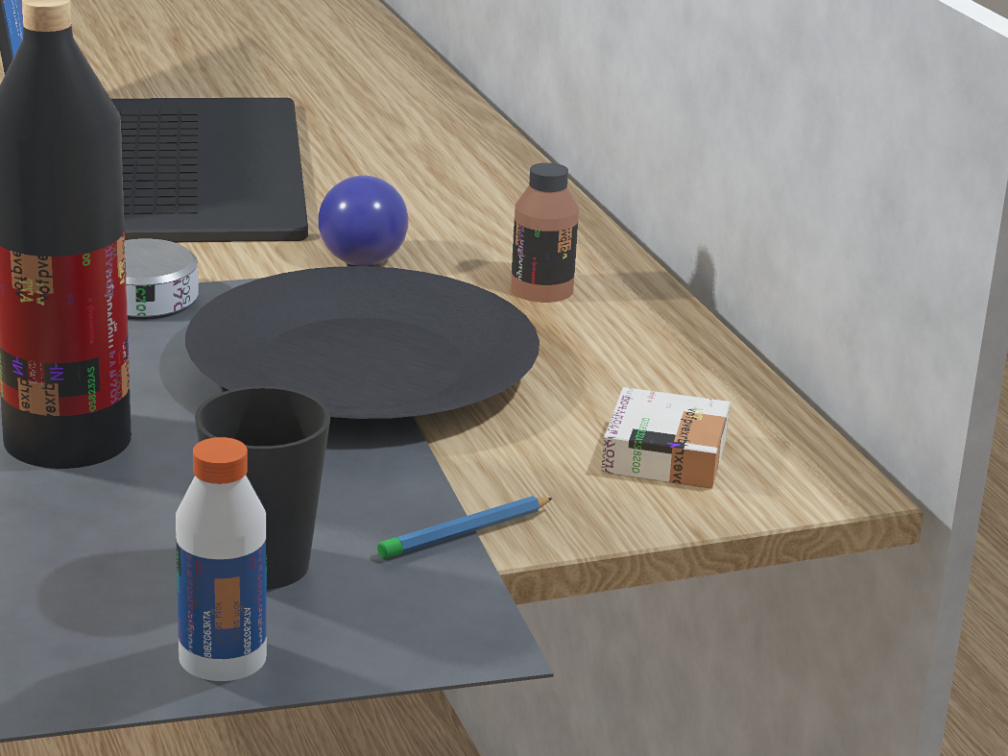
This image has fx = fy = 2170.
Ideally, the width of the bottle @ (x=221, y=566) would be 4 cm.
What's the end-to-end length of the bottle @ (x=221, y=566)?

Roughly 14 cm at its longest.

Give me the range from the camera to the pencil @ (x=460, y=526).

Its depth is about 138 cm.

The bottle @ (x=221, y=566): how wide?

Approximately 5 cm.

